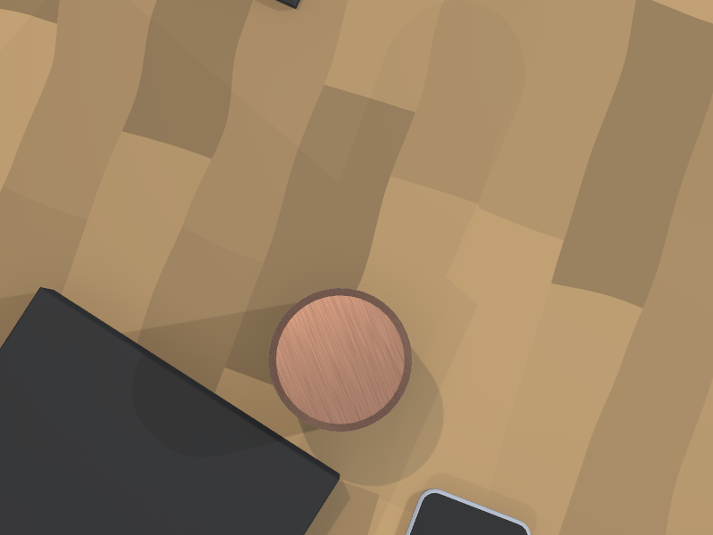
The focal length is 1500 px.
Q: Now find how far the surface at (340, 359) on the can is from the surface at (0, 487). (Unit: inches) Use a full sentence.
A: A string stretched from the surface at (340, 359) on the can to the surface at (0, 487) would measure 8.5 in.
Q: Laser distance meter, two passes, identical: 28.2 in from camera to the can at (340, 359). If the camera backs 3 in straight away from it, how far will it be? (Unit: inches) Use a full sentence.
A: That comes to 31.2 in.
